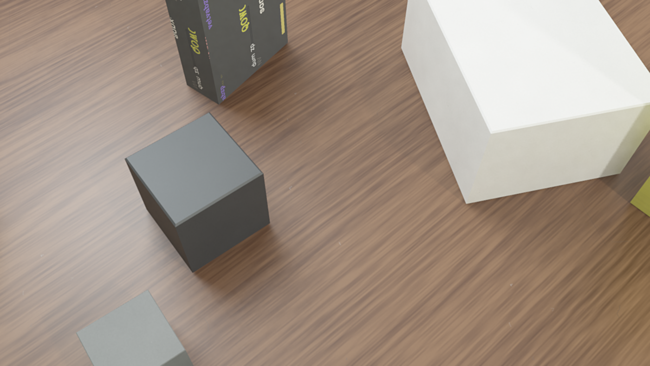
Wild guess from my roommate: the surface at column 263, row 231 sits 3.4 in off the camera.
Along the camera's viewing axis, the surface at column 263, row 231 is 13.1 in out.
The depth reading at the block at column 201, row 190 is 11.5 in.
